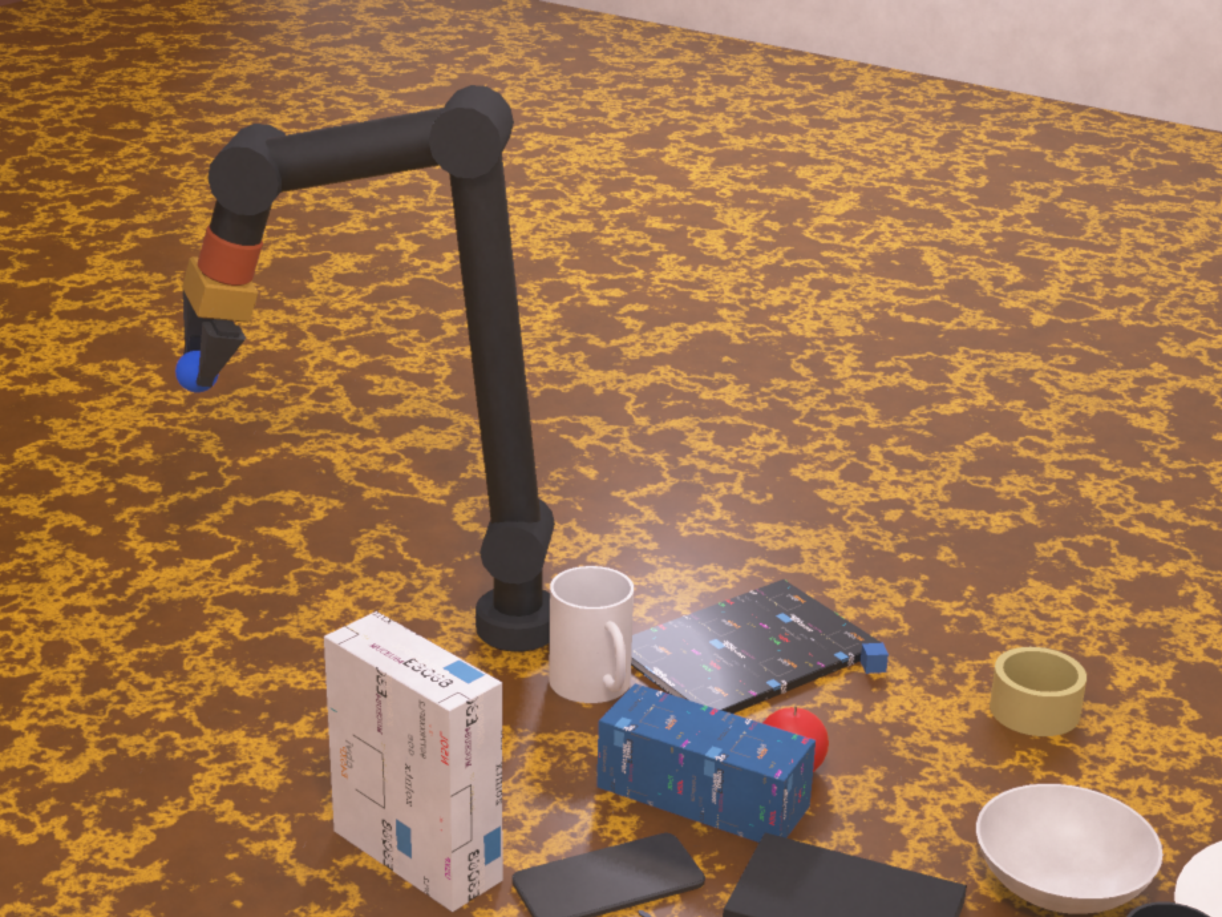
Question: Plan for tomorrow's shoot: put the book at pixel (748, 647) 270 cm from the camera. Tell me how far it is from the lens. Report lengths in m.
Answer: 2.06 metres

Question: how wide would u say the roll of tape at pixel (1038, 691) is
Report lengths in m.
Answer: 0.09 metres

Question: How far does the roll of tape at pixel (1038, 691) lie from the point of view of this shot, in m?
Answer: 1.94 metres

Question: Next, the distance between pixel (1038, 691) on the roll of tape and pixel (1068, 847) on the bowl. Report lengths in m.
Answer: 0.2 metres

